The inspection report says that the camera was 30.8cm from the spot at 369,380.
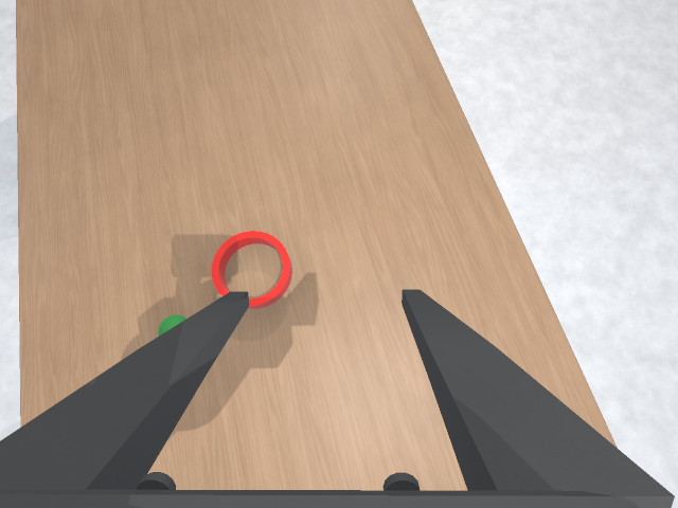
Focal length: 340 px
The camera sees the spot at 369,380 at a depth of 30.8cm.
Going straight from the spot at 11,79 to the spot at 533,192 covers 155.7cm.
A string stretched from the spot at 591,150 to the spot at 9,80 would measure 172.3cm.
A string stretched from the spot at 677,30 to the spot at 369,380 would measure 158.1cm.
